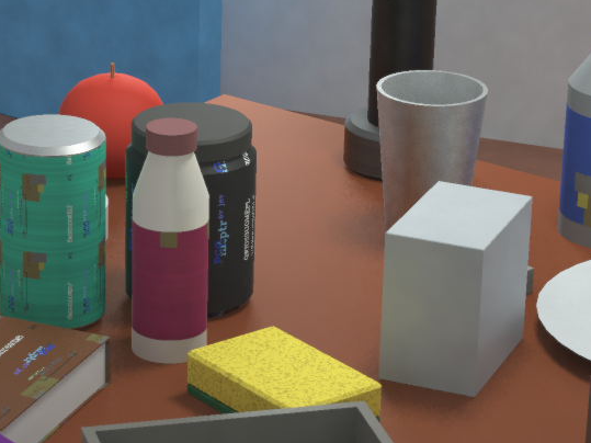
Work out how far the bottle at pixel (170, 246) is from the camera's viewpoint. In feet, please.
5.2 ft
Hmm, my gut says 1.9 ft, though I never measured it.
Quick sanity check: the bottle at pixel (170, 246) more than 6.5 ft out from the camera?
no
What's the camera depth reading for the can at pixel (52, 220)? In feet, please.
5.3 ft
